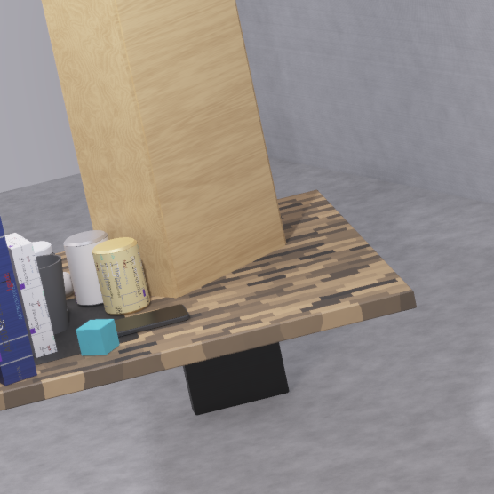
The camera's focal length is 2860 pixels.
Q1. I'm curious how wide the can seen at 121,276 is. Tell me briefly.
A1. Maybe 7 centimetres.

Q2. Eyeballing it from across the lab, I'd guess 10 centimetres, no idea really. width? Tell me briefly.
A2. 7 centimetres wide.

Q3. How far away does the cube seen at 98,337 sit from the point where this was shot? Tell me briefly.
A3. Roughly 438 centimetres from the viewpoint.

